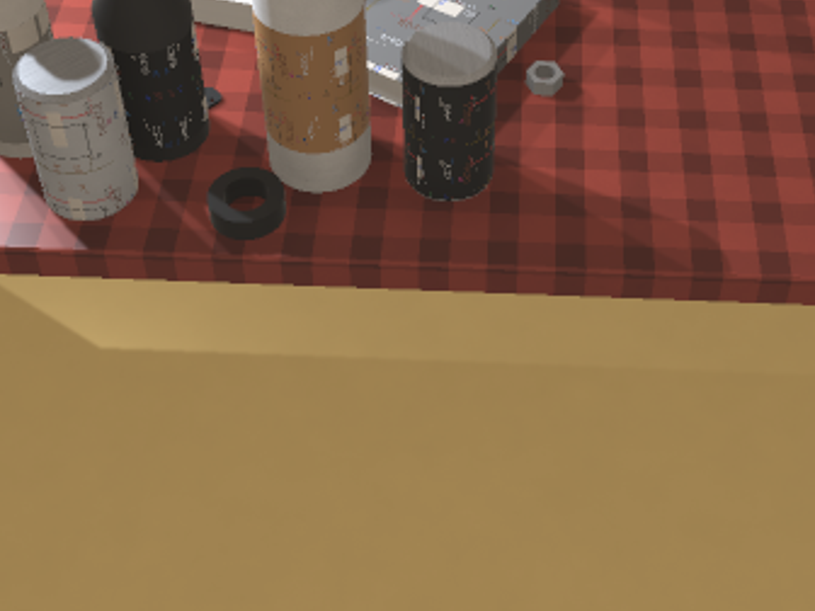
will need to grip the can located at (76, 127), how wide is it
63 millimeters

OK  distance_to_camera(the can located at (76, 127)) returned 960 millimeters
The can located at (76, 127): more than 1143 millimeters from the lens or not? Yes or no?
No

